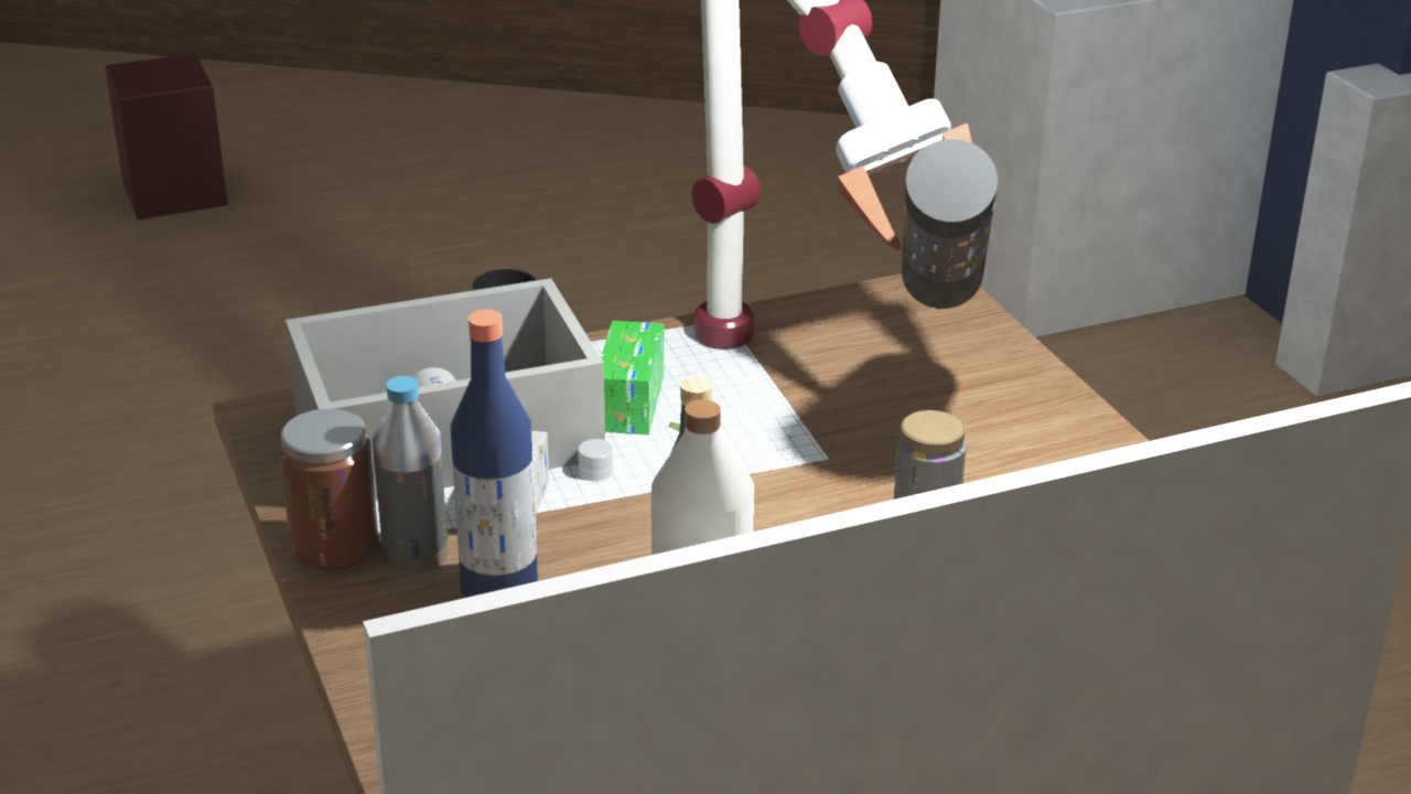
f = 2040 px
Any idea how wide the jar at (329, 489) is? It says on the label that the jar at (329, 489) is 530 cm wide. It looks closer to 9 cm, so I'd double-check that 530 cm.
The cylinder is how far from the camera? 216 cm.
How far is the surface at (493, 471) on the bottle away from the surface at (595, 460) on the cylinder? 27 cm.
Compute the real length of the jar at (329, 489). 16 cm.
